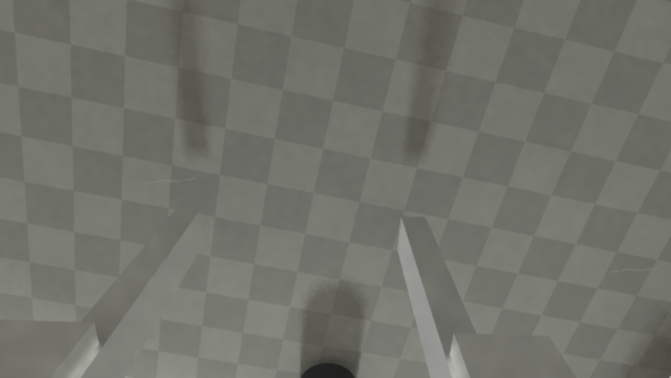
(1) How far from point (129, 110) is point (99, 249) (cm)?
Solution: Approximately 5.6 centimeters.
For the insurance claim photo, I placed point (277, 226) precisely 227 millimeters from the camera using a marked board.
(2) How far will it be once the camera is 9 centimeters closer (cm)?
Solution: 13.7 centimeters.
